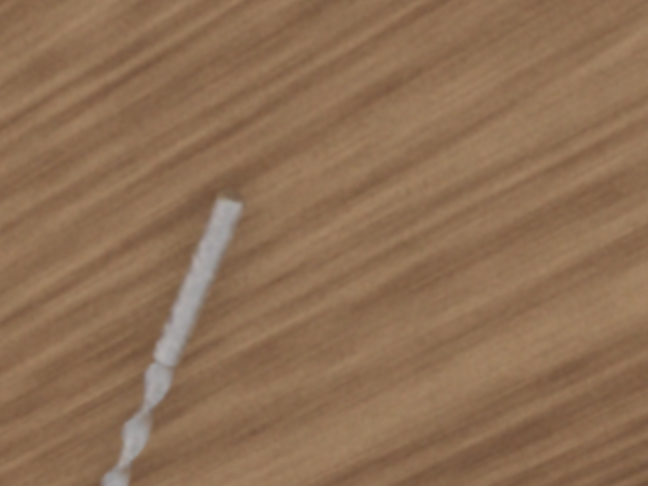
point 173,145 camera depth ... 15.4 cm.
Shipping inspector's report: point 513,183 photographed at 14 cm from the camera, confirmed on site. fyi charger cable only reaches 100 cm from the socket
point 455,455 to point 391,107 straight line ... 4.8 cm.
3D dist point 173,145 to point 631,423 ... 6.7 cm.
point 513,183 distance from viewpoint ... 14 cm.
